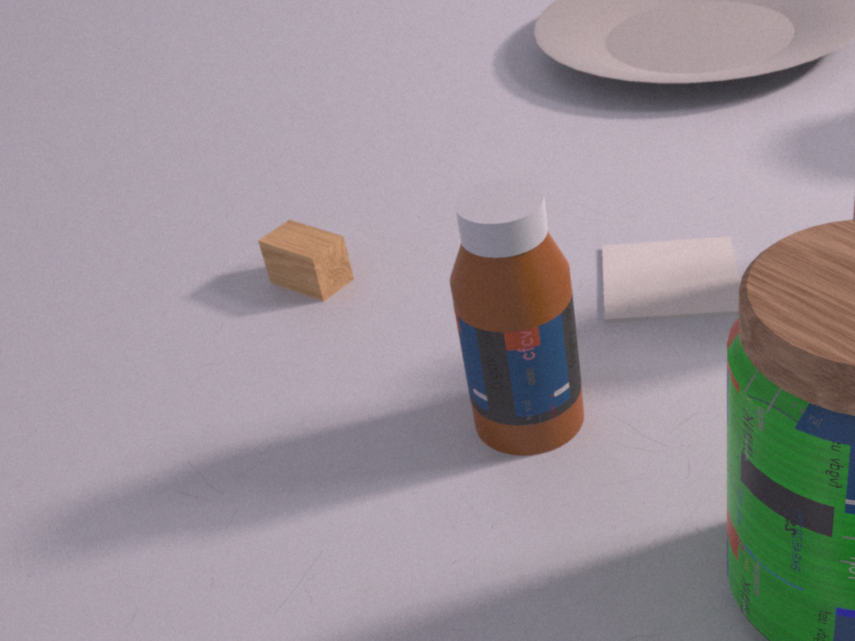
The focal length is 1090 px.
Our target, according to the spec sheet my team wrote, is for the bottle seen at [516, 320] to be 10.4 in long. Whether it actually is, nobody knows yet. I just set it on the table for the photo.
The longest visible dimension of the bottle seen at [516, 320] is 4 in.
